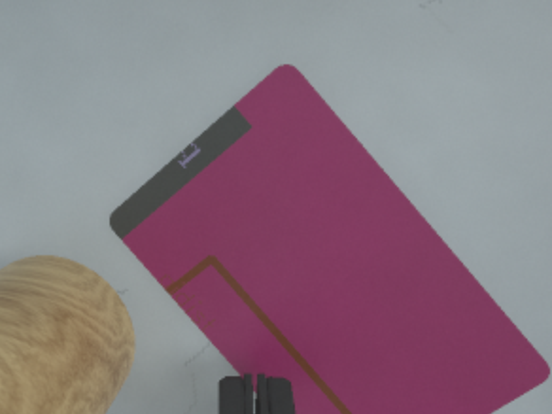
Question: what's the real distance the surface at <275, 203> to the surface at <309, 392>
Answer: The segment joining the surface at <275, 203> and the surface at <309, 392> has a length of 0.044 metres.

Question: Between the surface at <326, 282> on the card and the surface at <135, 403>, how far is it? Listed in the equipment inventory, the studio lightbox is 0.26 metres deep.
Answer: The straight-line distance between the surface at <326, 282> on the card and the surface at <135, 403> is 0.056 metres.

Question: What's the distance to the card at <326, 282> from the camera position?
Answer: The distance between the lens and the card at <326, 282> is 0.149 metres.

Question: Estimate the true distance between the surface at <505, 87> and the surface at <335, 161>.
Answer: The segment joining the surface at <505, 87> and the surface at <335, 161> has a length of 0.035 metres.

